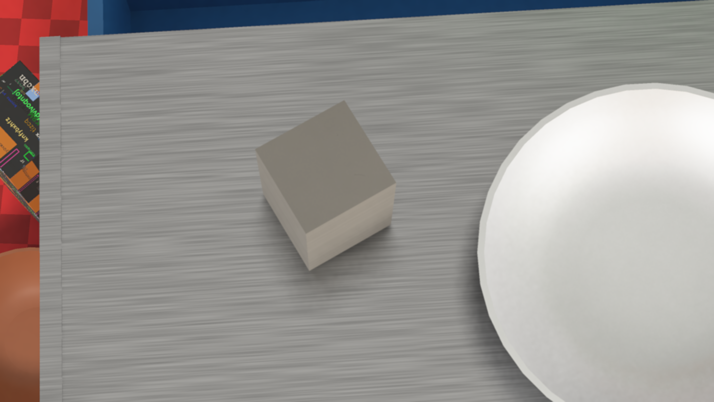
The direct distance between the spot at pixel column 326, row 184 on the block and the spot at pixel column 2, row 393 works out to 68.7 centimetres.
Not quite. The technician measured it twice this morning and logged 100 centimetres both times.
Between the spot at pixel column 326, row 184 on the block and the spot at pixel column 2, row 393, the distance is 100 centimetres.
